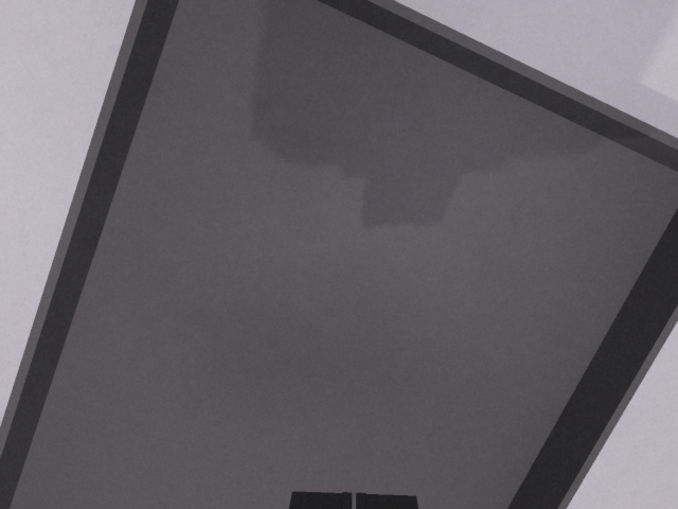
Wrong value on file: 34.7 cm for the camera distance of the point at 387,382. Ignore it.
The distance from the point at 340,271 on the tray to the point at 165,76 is 9.1 cm.
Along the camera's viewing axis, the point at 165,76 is 16.6 cm out.
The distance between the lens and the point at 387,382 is 19.3 cm.
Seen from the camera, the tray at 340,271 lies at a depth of 18.3 cm.
